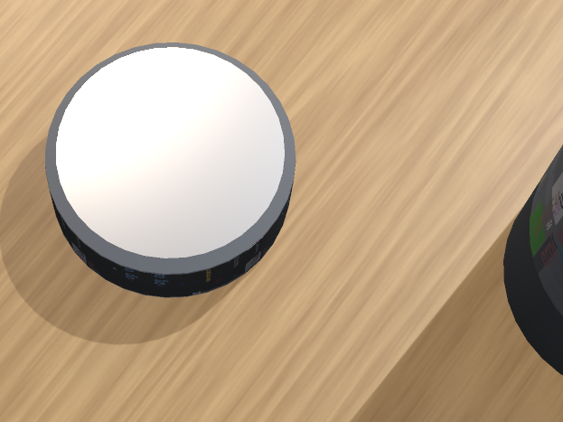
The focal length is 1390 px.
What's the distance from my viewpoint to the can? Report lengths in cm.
46.3 cm
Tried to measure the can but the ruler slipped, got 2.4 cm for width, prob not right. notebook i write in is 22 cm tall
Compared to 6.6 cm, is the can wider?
yes
